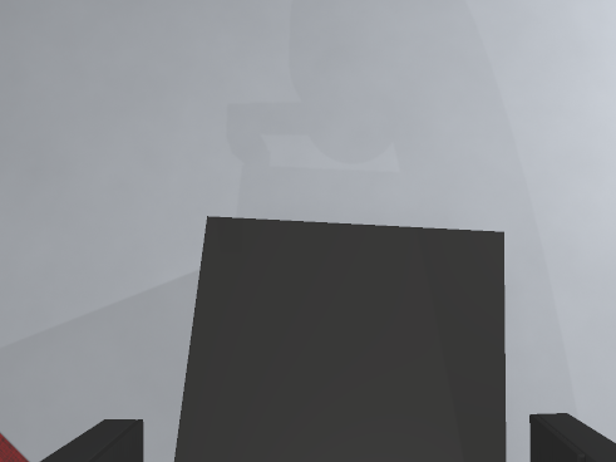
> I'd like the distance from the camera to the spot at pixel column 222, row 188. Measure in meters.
0.342 m
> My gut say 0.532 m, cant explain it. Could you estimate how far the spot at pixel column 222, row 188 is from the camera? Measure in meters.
0.342 m
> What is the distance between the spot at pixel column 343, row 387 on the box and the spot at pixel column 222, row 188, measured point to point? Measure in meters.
0.183 m
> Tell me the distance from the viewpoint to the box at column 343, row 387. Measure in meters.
0.213 m
